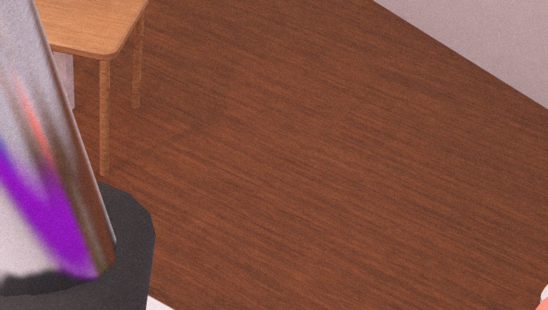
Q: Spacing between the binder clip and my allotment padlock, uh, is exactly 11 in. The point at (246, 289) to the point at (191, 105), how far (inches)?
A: 34 in or so.
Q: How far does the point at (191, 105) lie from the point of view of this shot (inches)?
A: Its depth is about 88.2 in.
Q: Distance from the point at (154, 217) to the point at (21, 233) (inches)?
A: Estimated: 61 in.
